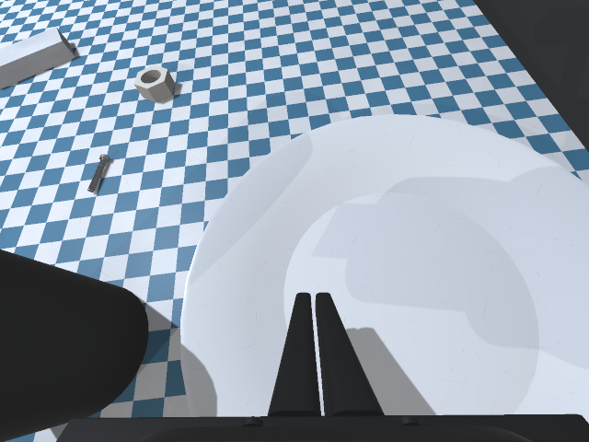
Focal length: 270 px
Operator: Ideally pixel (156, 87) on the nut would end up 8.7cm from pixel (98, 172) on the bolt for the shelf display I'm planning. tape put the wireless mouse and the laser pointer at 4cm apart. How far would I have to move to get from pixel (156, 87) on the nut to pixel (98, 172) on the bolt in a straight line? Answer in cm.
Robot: roughly 8.2 cm
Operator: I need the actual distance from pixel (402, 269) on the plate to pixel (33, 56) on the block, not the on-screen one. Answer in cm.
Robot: ~36.4 cm
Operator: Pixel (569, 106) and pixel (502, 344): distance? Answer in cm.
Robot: About 40.7 cm apart.
